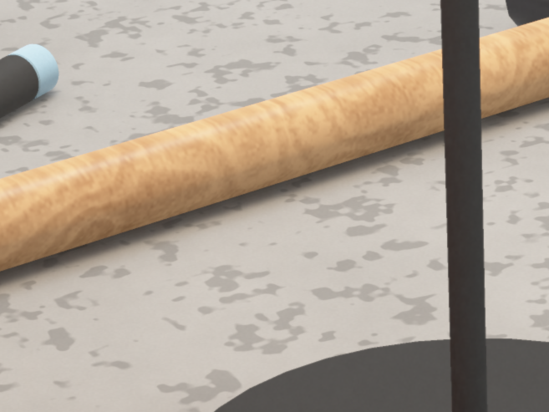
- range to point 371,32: 33.9 inches.
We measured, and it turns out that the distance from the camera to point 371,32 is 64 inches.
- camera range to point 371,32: 64 inches.
